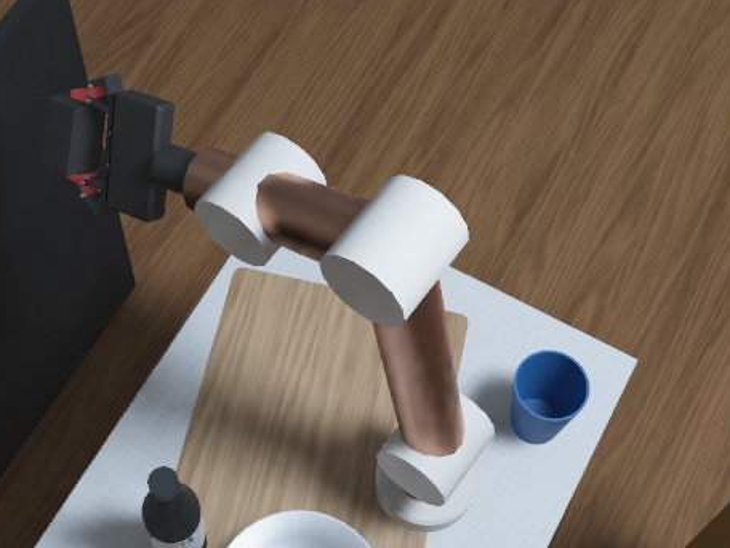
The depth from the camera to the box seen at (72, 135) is 134.8 cm.
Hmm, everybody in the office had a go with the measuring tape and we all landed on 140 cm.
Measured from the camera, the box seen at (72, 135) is 140 cm away.
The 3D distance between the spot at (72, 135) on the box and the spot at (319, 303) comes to 43.1 cm.
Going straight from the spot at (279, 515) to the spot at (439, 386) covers 34.1 cm.
